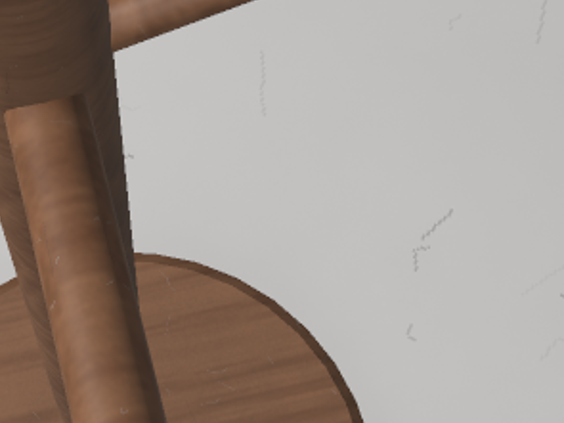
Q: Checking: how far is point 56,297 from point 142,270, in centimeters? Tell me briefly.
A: Straight-line distance, point 56,297 to point 142,270: 38.2 cm.
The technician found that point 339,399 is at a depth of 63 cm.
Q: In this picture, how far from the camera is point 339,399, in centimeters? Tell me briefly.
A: The depth of point 339,399 is 63 cm.
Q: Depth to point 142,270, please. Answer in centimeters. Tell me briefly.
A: The camera sees point 142,270 at a depth of 63.6 cm.
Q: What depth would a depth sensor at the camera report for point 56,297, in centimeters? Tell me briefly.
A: The distance from the camera to point 56,297 is 25.4 cm.
